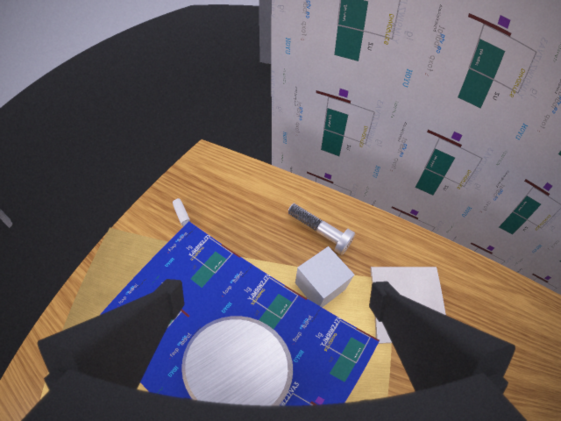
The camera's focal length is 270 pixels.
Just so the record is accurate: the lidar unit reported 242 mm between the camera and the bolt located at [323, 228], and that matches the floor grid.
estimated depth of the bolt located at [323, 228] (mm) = 242
